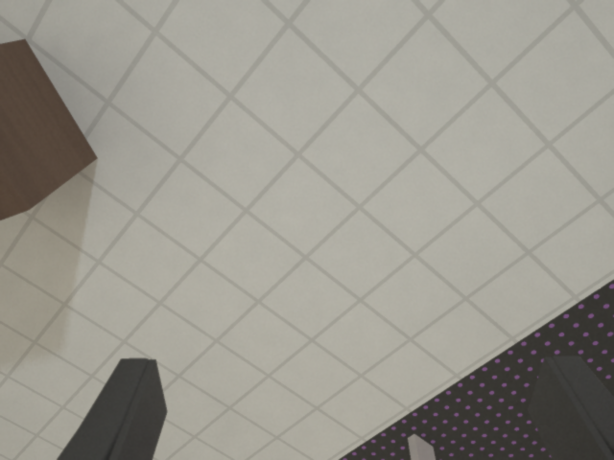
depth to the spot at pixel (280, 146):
18 centimeters
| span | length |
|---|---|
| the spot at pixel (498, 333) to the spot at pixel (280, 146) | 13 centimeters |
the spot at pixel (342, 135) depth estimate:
17 centimeters
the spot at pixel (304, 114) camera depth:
17 centimeters
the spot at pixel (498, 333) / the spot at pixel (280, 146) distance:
13 centimeters
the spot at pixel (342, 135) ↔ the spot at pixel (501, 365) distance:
147 centimeters
